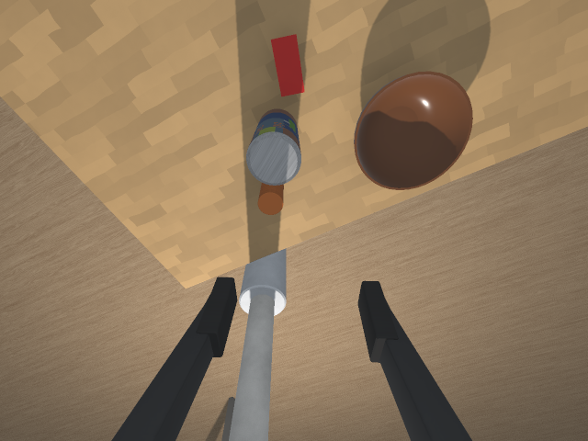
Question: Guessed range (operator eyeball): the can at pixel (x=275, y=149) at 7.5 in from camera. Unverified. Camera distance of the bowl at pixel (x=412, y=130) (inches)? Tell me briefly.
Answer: The bowl at pixel (x=412, y=130) sits about 14.8 in away.

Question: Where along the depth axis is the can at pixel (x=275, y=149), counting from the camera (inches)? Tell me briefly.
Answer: The depth is 10 in.

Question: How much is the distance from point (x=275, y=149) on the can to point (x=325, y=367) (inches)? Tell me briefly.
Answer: Around 74.3 in.

